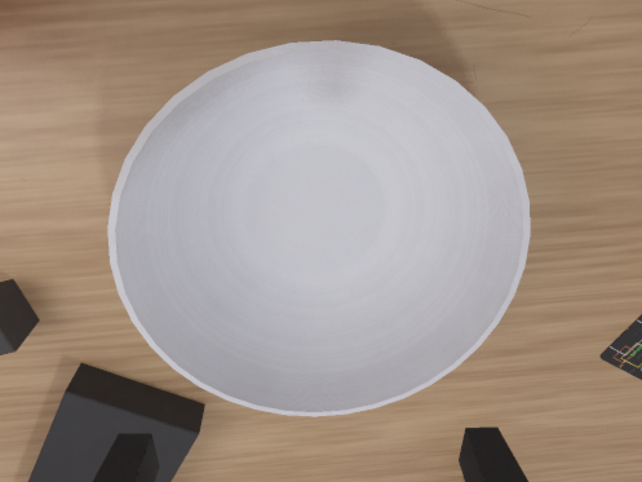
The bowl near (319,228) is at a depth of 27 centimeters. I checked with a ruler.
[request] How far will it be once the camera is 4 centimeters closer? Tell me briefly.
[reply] That comes to 23 centimeters.
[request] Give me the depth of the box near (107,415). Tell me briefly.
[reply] The depth is 29.3 centimeters.
